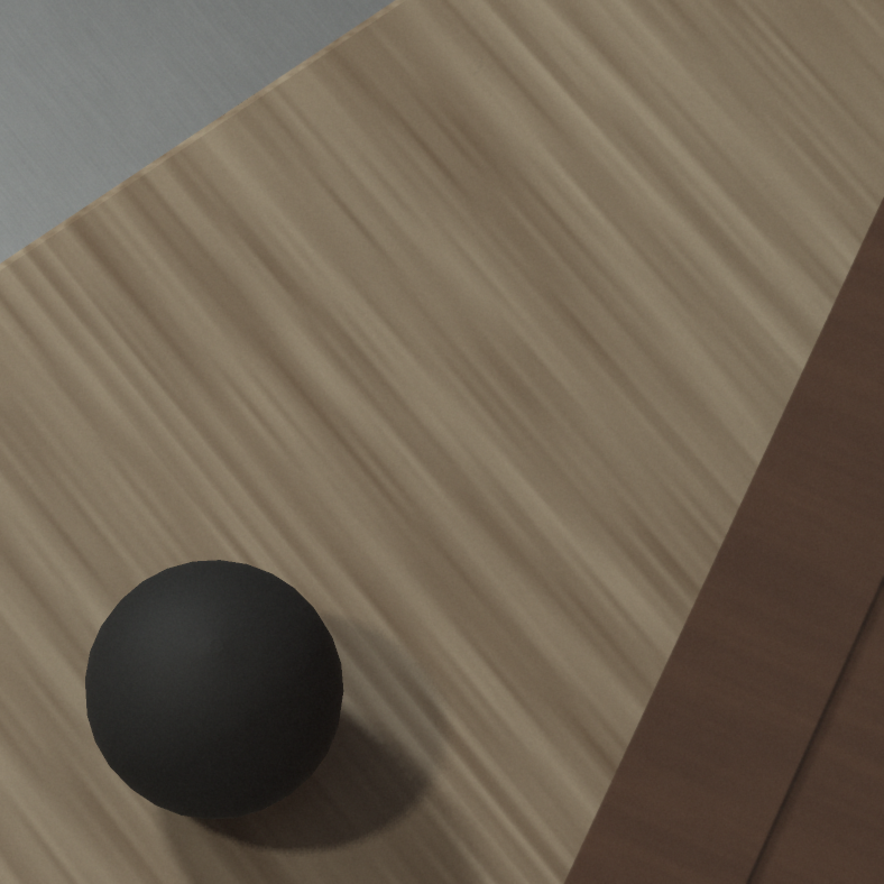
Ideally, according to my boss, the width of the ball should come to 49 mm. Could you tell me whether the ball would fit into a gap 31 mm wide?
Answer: No
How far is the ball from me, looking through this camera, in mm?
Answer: 624
